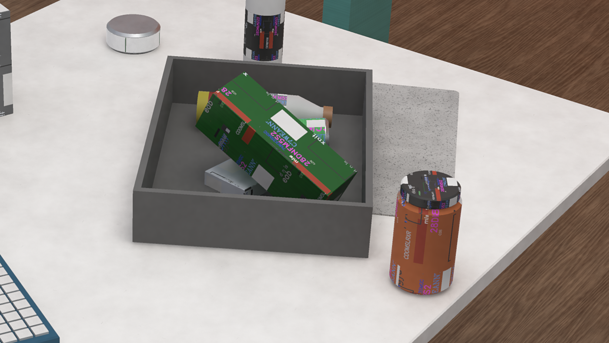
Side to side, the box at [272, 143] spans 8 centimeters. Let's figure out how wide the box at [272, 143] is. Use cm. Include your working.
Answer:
Actual size = 8.0 cm (your figure)
No estimate is needed, so the answer is 8.0 cm.
